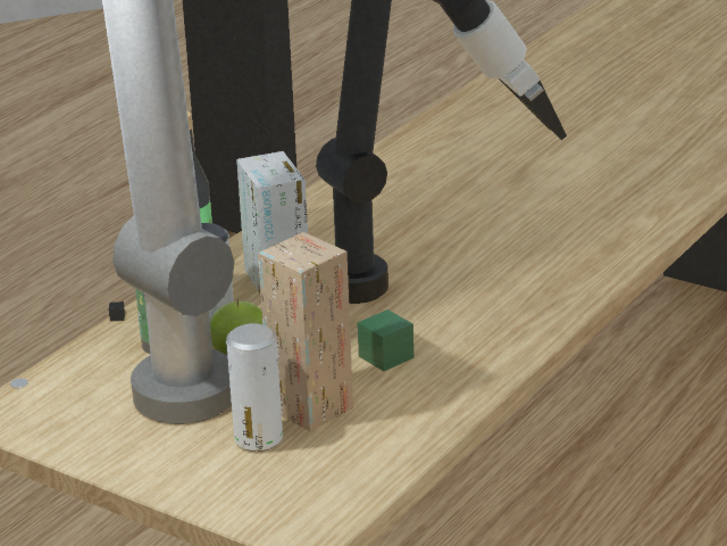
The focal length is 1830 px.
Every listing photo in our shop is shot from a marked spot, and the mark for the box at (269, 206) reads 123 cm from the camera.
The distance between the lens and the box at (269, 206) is 123 cm.
